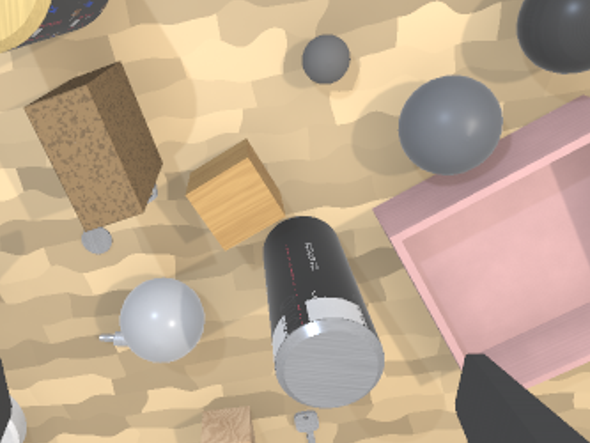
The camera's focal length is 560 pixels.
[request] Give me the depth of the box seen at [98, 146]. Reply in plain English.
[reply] The range from the camera to the box seen at [98, 146] is 261 millimeters.
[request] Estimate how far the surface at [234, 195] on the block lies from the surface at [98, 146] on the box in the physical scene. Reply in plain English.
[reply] The 3D distance between the surface at [98, 146] on the box and the surface at [234, 195] on the block comes to 89 millimeters.
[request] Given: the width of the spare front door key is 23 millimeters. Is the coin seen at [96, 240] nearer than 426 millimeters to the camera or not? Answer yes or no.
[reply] yes
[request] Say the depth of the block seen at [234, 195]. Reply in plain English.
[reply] The block seen at [234, 195] has a depth from the camera of 325 millimeters.
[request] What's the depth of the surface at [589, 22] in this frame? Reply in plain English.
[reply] The z-distance from the camera to the surface at [589, 22] is 296 millimeters.
